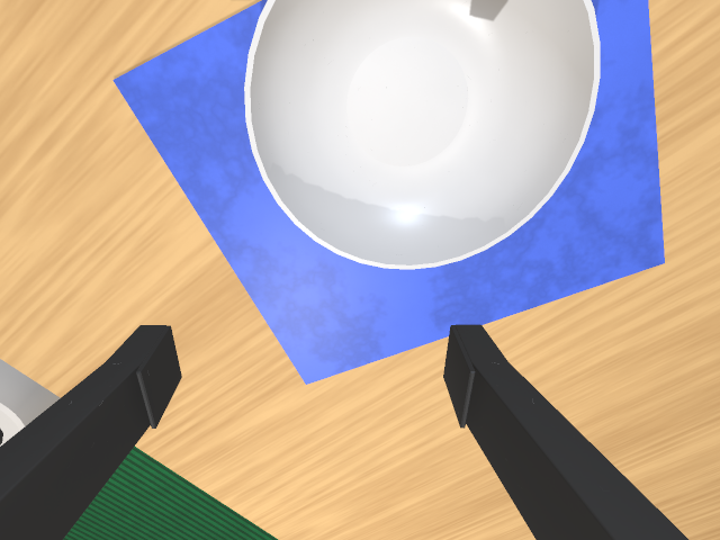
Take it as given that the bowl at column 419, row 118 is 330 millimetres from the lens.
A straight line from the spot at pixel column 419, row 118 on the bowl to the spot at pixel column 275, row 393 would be 332 millimetres long.
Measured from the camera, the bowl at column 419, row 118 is 330 millimetres away.
